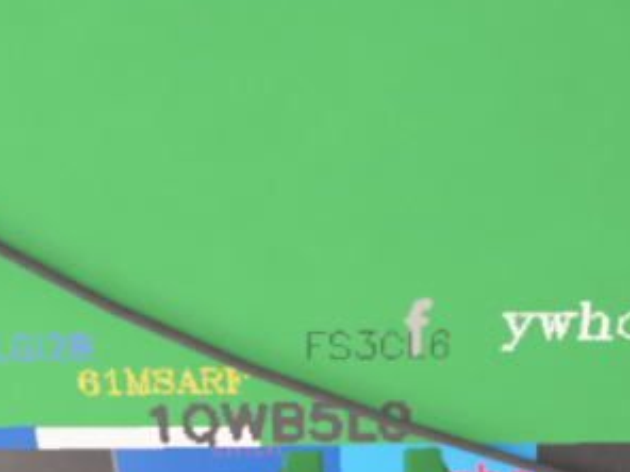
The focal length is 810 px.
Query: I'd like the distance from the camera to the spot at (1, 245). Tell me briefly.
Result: That's 20.1 cm.
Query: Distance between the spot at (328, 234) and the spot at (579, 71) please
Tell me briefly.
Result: Estimated: 7 cm.
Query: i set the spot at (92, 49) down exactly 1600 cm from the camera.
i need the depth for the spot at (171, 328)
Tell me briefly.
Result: About 20.7 cm from the camera.
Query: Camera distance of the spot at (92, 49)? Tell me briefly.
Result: About 18.9 cm, going by the photo. Is 1600 cm a typo?
